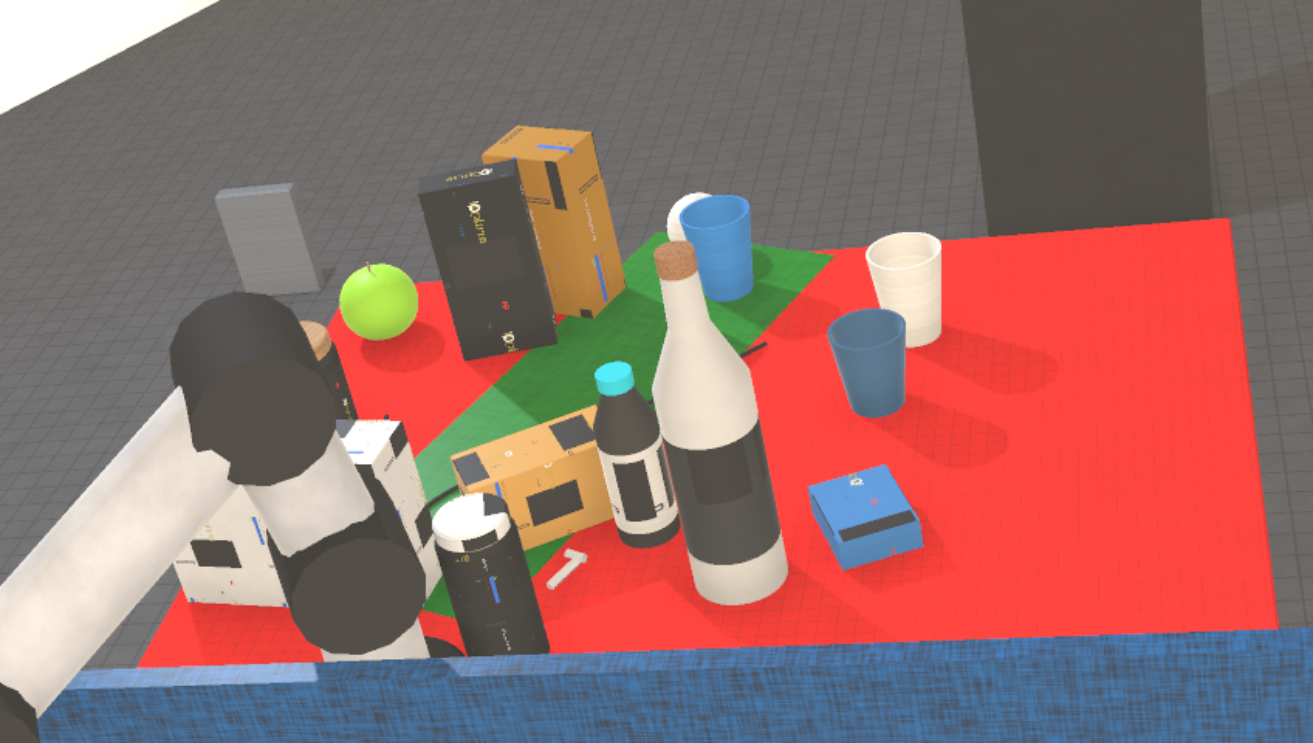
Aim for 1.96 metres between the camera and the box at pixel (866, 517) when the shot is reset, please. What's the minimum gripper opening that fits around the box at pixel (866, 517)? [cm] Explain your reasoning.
Depth: about 166.7 cm
Edges: (822, 529), (910, 503)
Apparent span = sqrt((910 - 822)^2 + (529 - 503)^2) = 92 px
Focal length: about 2090 px
Physical span = depth * apparent span / focal length = 166.7 * 92 / 2090 = 7.3 cm
